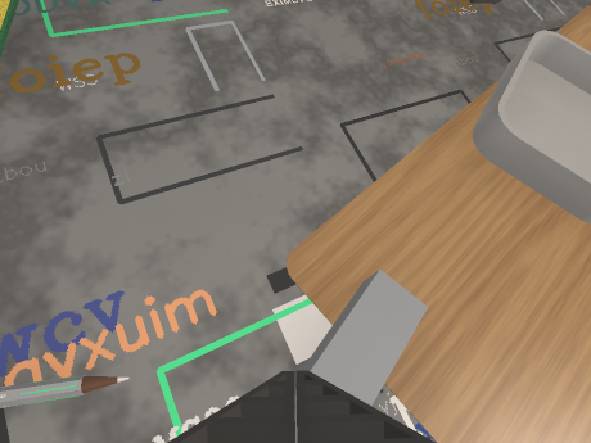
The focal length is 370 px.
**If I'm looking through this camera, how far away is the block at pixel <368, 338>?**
Depth: 0.167 m.

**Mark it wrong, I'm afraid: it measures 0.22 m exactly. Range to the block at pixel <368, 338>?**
Using the given value, 0.22 m.

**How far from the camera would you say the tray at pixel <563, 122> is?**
The depth is 0.372 m.

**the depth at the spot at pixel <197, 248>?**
That's 0.256 m.

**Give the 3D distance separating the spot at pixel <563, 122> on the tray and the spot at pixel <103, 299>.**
Straight line: 0.439 m.

